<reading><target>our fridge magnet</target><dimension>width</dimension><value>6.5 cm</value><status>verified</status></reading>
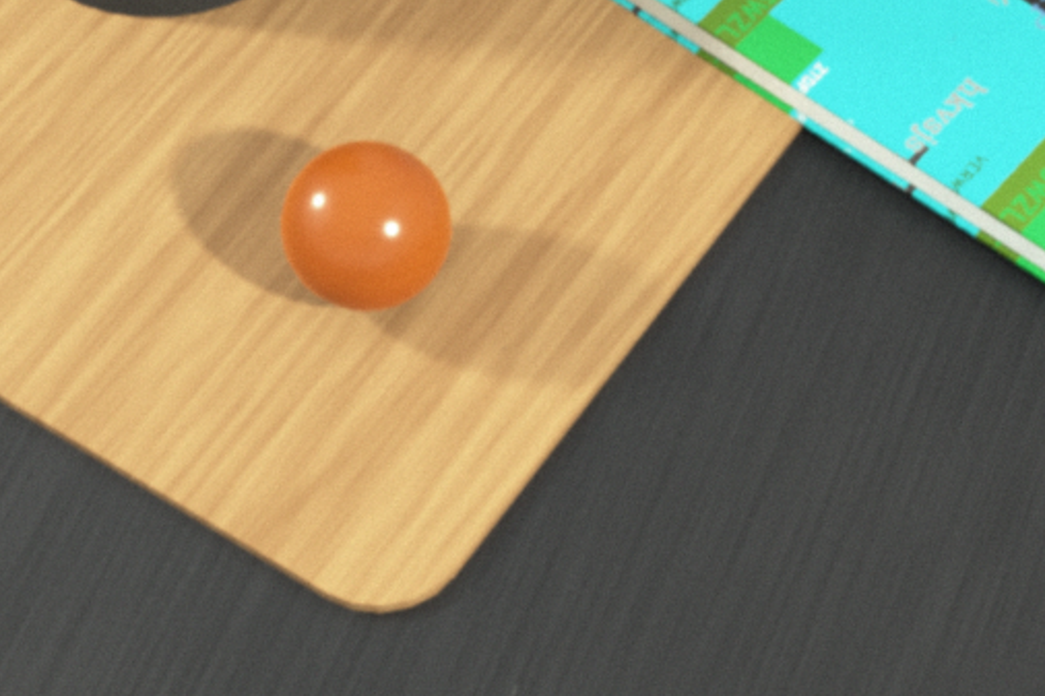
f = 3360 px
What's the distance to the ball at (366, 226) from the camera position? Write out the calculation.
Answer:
Actual size ~ 3.0 cm
Opposite edges: (281, 226), (451, 226)
Apparent size = 451 - 281 = 170 px
Distance from the camera = focal length * actual size / apparent size = 3360 * 3.0 / 170 = 59.3 cm
